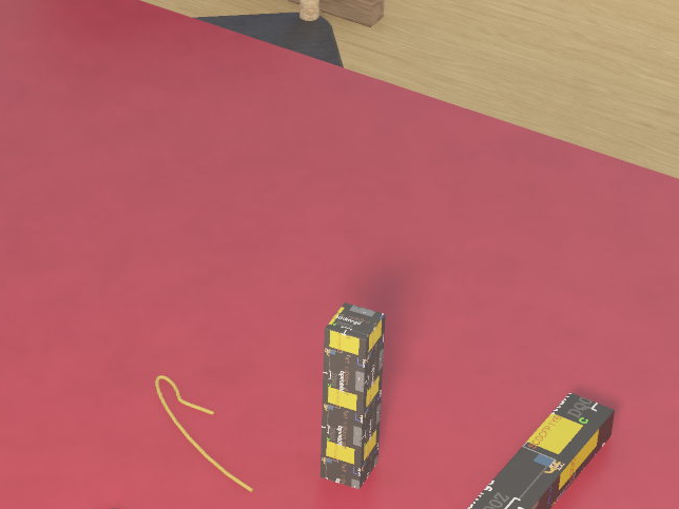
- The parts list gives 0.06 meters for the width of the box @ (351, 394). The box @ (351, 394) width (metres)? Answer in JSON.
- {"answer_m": 0.06}
